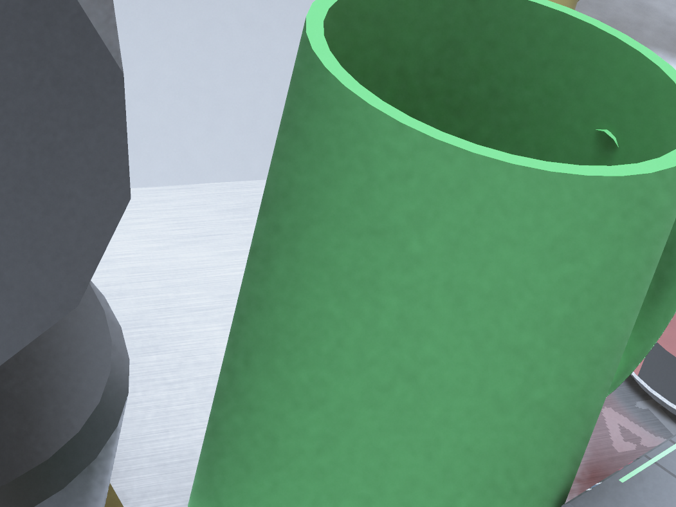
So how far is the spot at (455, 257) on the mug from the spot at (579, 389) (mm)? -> 40 mm
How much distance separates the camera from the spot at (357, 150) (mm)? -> 270 mm
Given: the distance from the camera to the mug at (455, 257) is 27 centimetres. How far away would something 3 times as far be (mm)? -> 810 mm
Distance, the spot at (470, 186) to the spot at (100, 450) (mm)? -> 86 mm
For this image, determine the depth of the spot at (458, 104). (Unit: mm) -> 330 mm
